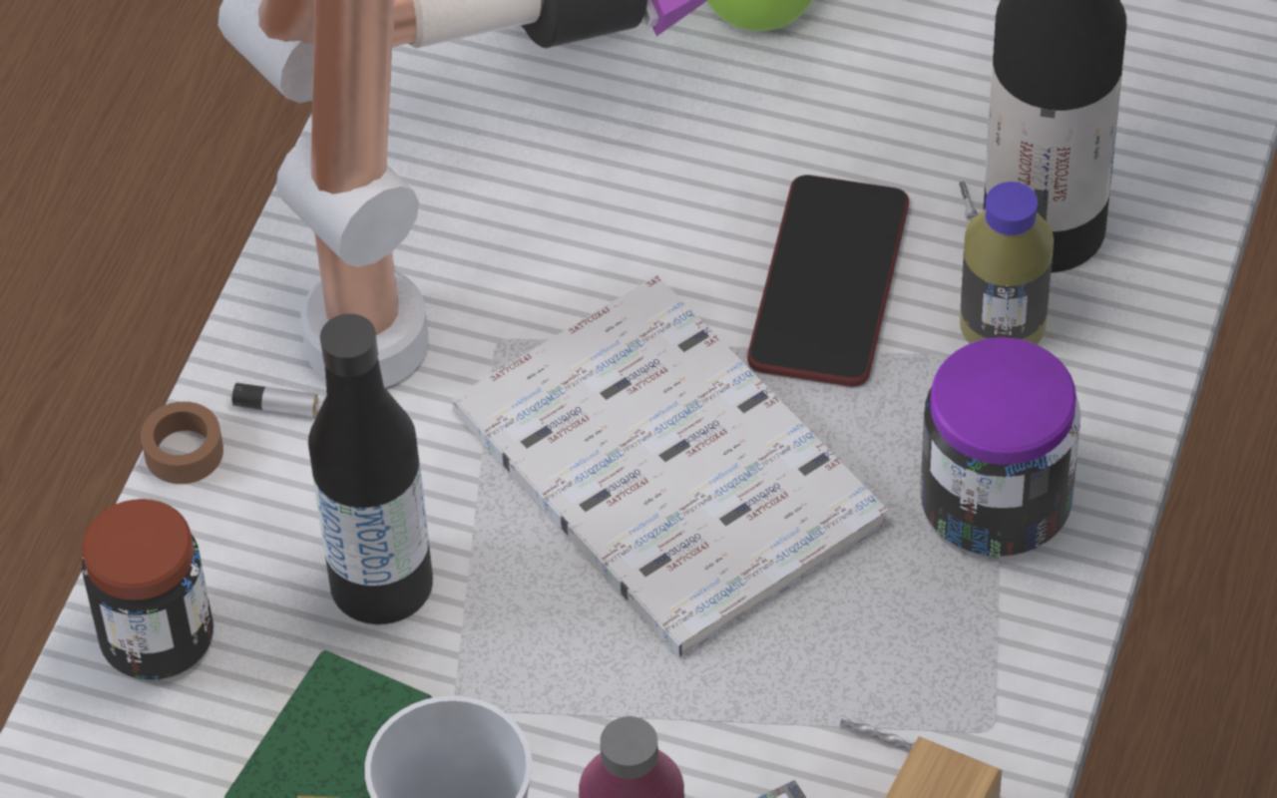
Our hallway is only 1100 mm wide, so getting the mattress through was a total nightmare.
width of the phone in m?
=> Width-wise, the phone comes in at 0.07 m.
